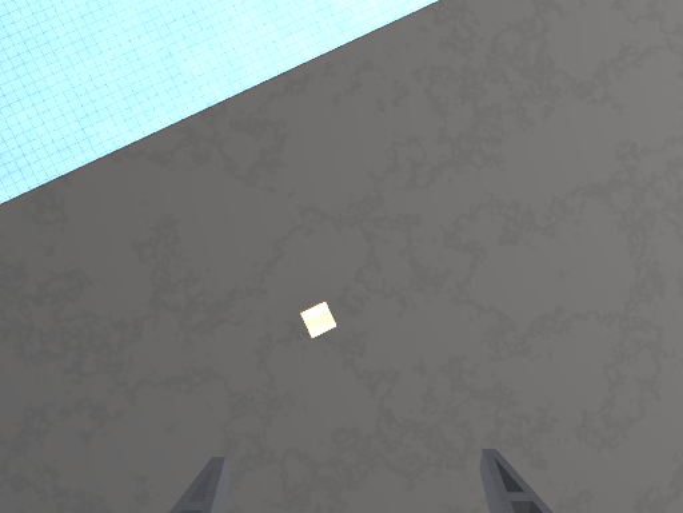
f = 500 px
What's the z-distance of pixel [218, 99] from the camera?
118.3 cm.
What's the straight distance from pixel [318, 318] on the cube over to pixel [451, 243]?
13.5 cm.
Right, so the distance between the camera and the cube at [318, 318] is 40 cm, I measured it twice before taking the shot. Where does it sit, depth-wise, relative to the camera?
40 cm.
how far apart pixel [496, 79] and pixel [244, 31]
91.7 cm.
